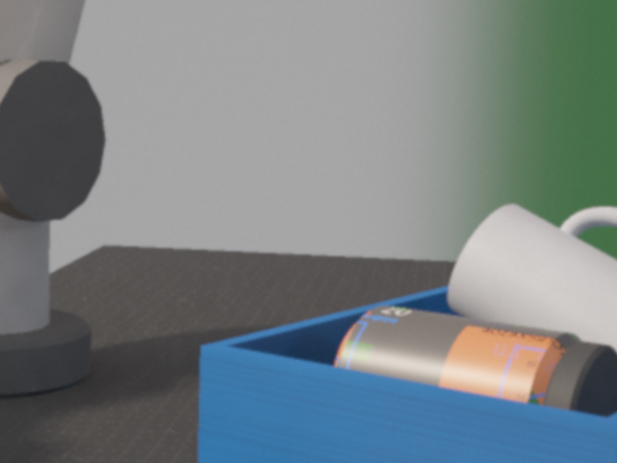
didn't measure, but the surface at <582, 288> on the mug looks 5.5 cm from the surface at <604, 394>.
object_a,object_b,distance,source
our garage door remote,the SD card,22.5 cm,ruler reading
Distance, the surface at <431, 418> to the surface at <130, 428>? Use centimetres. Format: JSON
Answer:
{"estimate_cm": 25.8}
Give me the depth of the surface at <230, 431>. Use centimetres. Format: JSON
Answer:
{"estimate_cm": 59.8}
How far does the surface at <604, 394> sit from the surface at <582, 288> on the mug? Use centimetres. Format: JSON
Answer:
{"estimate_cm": 7.5}
